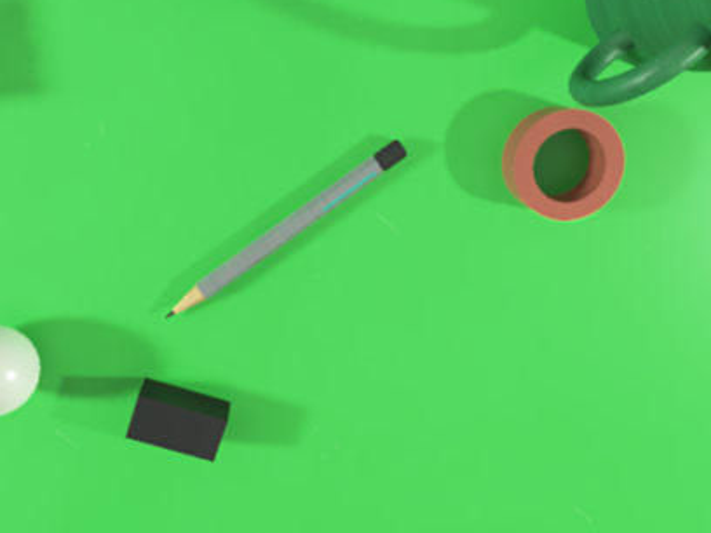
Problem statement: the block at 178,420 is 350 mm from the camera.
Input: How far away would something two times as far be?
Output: 700 mm
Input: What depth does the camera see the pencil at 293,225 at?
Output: 344 mm
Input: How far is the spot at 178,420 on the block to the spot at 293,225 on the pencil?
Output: 102 mm
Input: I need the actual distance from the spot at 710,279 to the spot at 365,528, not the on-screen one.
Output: 206 mm
